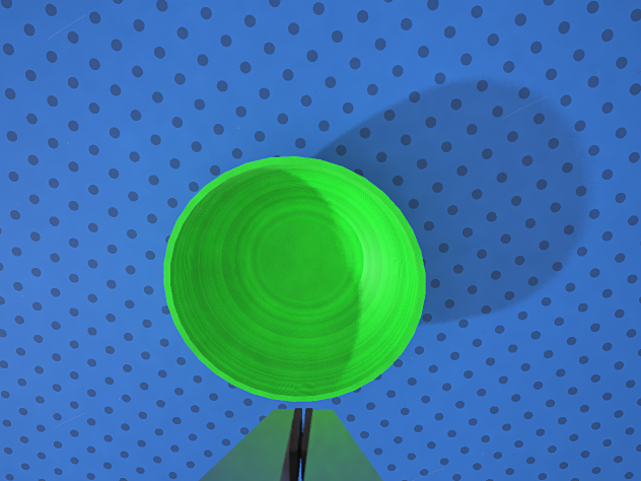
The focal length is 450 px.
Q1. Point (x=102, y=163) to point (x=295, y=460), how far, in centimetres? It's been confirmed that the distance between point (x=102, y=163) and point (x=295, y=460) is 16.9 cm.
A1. 16.9 cm.

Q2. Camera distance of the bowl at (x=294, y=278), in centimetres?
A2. Roughly 22.4 cm.

